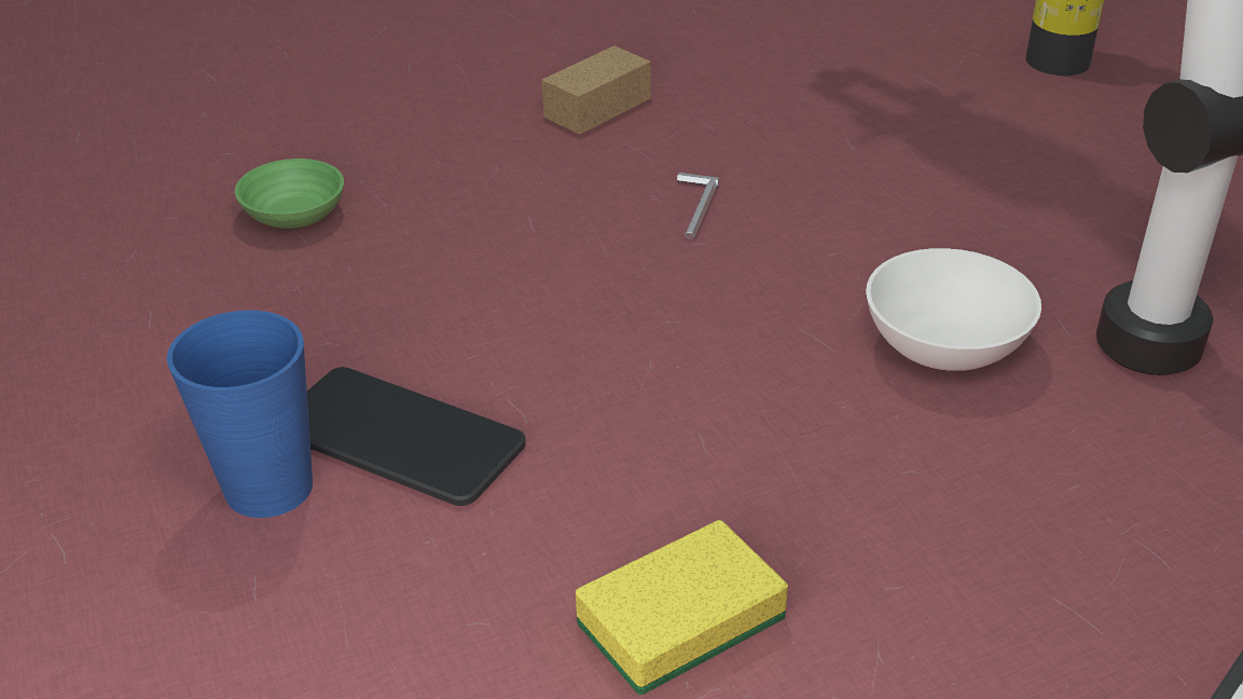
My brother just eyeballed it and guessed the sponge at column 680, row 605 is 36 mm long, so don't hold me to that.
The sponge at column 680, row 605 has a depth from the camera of 803 mm.
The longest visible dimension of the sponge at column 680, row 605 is 106 mm.
